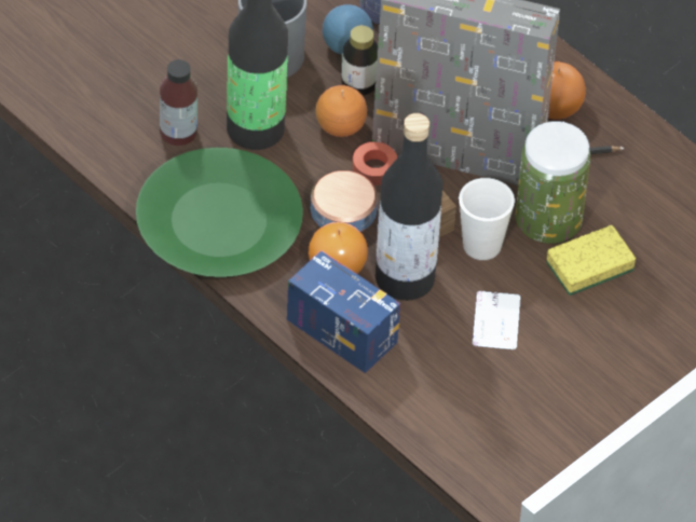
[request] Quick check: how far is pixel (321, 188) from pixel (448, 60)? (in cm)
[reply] 24cm
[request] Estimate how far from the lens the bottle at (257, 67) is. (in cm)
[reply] 523cm
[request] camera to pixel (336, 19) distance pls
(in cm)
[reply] 542cm
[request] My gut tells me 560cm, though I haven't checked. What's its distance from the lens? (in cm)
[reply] 542cm
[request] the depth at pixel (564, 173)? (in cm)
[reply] 517cm
